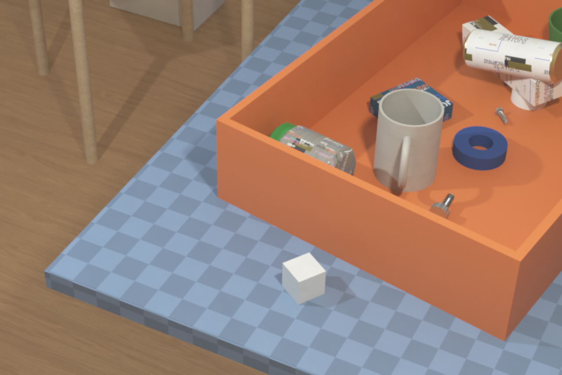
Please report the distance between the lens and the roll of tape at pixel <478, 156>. ~153 cm
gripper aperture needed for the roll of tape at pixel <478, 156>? ~7 cm
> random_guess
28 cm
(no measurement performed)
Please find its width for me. ~7 cm
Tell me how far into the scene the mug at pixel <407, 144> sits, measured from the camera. ~143 cm
